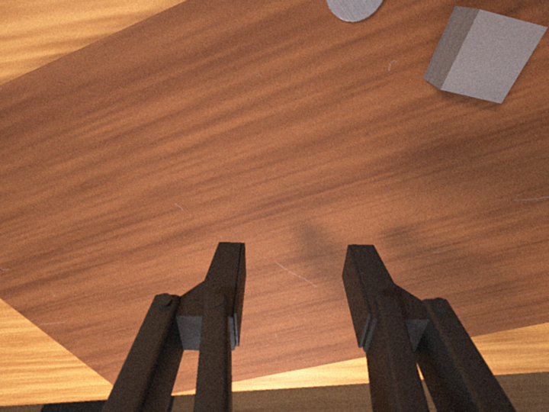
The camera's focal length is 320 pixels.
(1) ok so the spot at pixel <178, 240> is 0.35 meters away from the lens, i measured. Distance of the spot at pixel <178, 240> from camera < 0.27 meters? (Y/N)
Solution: N
